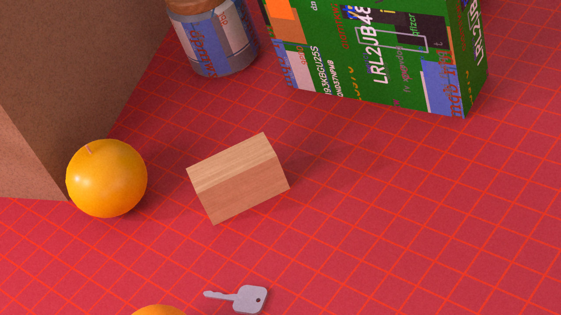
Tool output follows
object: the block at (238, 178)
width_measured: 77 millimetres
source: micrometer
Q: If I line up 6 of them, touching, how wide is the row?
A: That comes to 462 millimetres.
